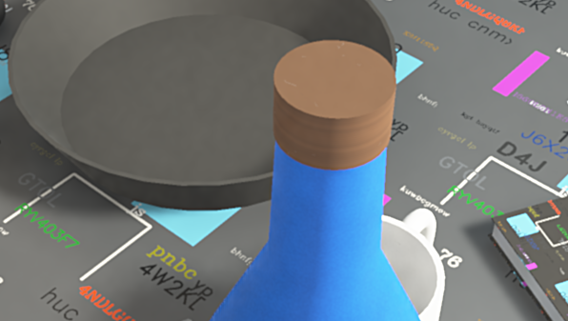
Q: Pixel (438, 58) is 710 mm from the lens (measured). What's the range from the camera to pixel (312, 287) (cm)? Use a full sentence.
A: Pixel (312, 287) is at a depth of 28.2 centimeters.
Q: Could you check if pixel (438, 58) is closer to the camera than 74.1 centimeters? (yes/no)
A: Yes
